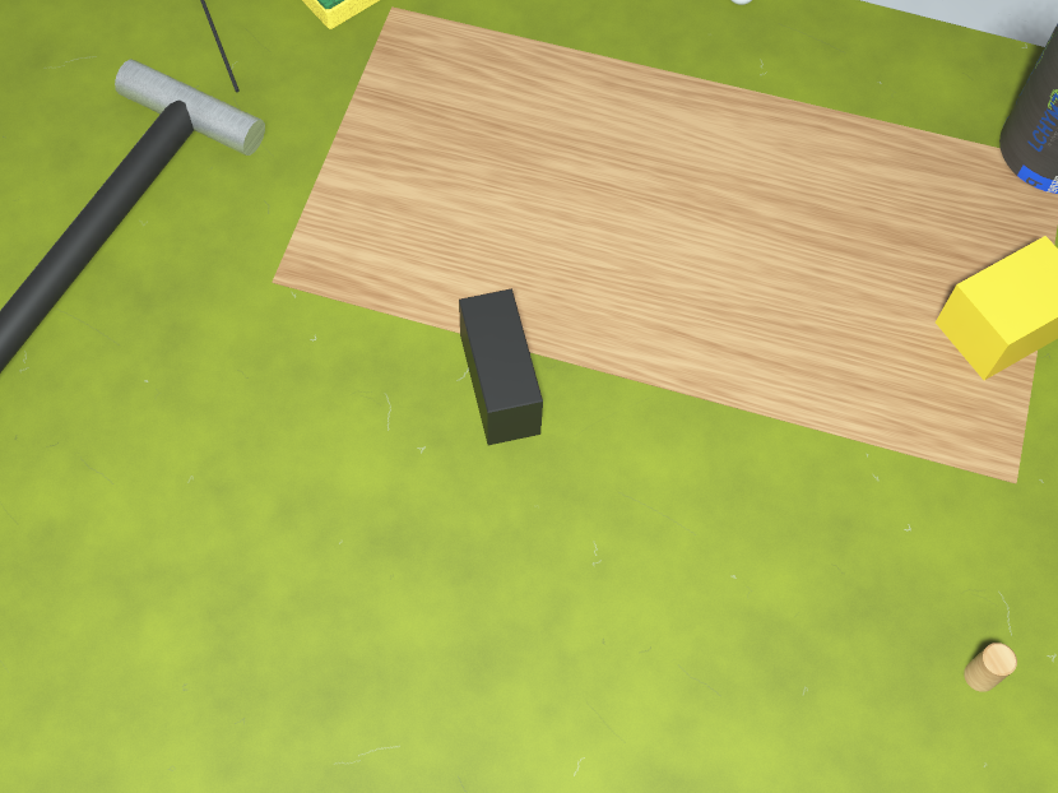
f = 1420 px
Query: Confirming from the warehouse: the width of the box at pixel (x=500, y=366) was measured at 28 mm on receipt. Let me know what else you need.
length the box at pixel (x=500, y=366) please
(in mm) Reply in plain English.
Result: The span of the box at pixel (x=500, y=366) along its longest direction is 69 mm.
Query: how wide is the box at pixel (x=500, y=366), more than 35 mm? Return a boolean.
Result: False
